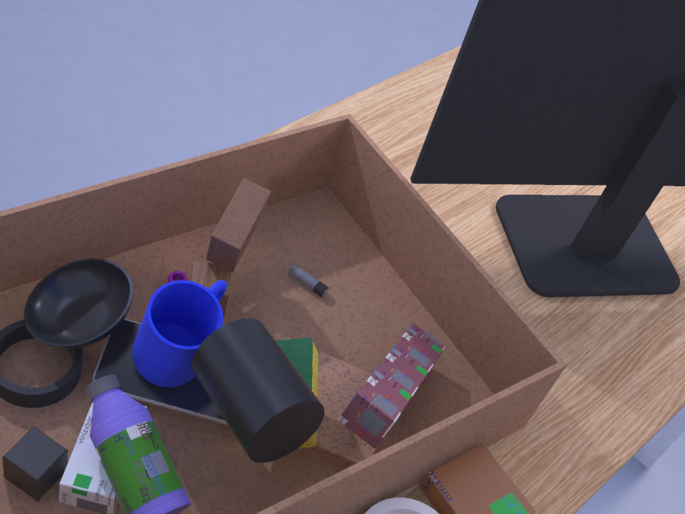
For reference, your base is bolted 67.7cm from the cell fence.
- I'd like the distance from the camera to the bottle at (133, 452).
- 85.1cm
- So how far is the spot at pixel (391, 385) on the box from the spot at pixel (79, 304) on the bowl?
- 33.5cm
